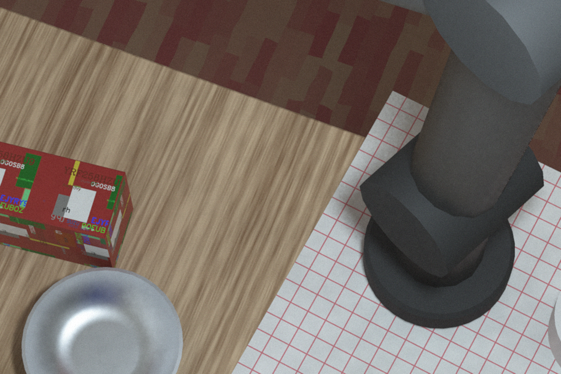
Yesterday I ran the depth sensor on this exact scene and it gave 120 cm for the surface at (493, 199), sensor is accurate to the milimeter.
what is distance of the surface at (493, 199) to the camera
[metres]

From what you told me, 1.2 meters.

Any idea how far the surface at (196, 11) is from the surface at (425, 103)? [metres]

I get 0.27 meters.

